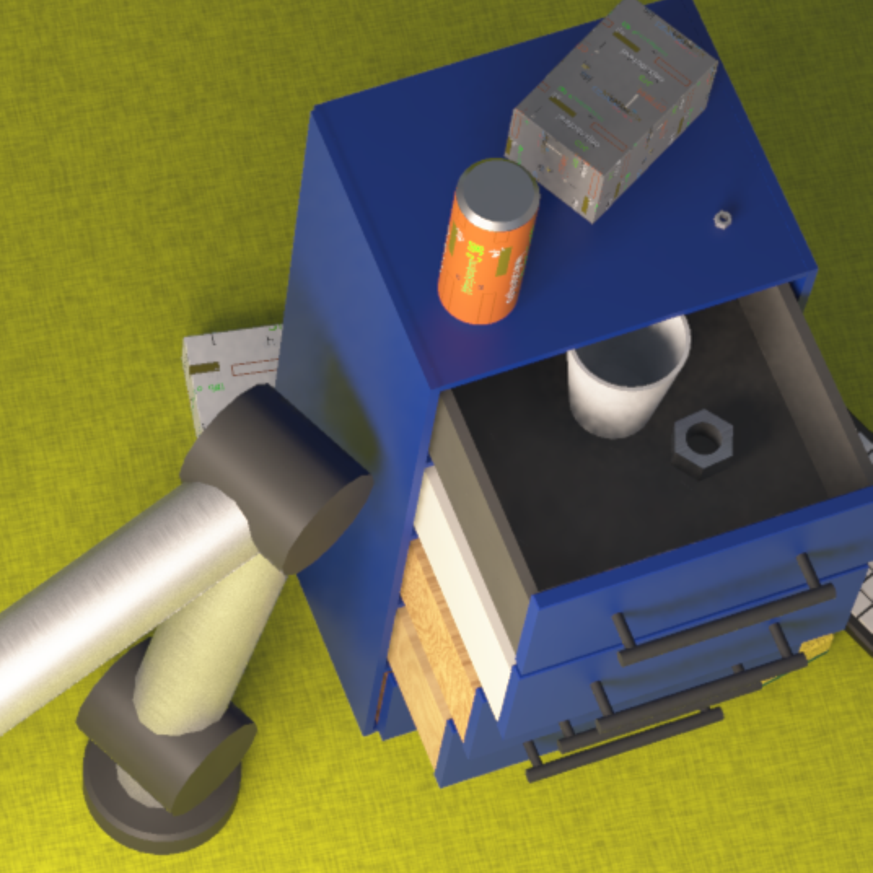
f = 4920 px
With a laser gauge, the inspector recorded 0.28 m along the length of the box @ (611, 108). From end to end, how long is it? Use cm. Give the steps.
Actual size ≈ 28.0 cm (as stated)
So the length is 28.0 cm.
